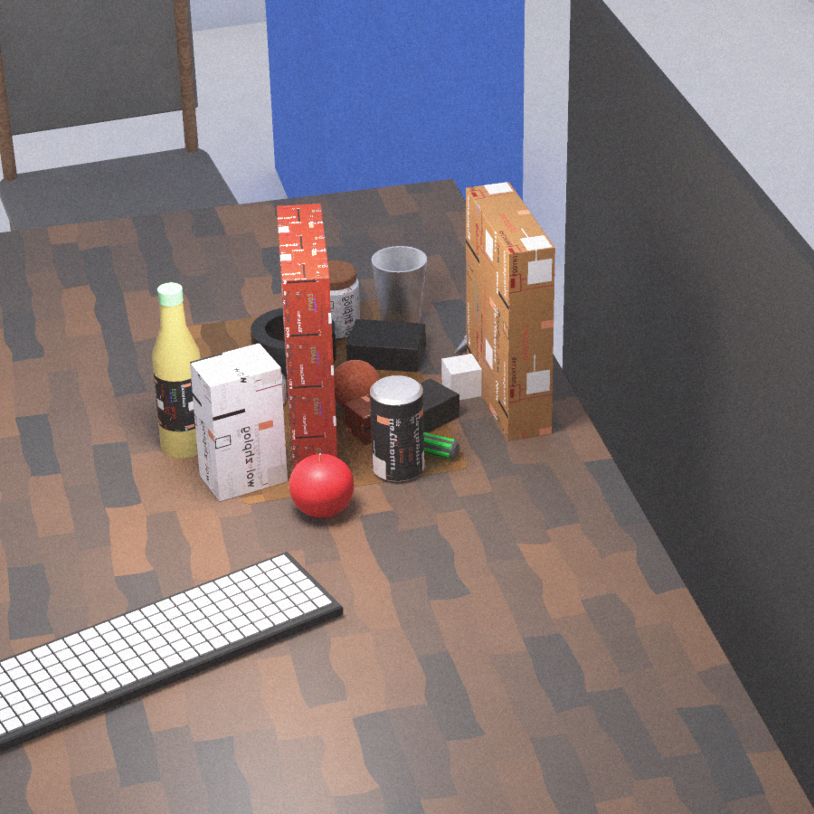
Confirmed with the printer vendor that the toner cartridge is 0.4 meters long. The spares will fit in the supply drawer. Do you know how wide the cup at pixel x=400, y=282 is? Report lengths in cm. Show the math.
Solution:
Distance ≈ 293.8 cm
Edges: (375, 284), (423, 284)
Size in pixels = 423 − 375 = 48 px
Focal length ≈ 2120 px
Actual size = distance × size in pixels ÷ focal length = 293.8 × 48 ÷ 2120 = 6.7 cm
